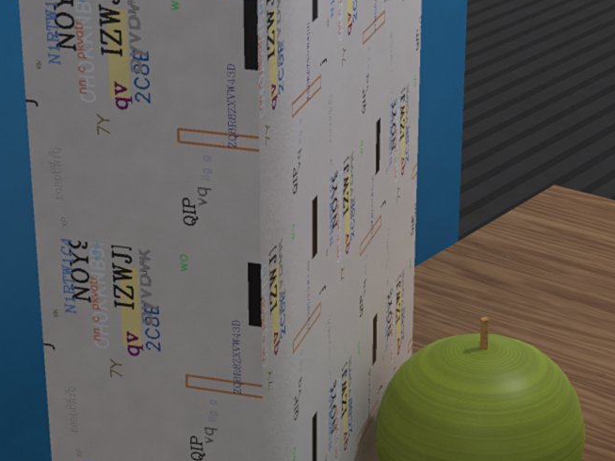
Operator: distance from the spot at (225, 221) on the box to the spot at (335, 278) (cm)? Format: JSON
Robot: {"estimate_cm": 7.9}
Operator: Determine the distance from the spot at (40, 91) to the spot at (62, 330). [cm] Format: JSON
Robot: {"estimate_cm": 6.4}
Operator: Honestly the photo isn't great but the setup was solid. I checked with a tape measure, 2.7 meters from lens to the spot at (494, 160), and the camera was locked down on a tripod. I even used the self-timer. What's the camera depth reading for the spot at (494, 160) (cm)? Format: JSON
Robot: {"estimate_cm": 270}
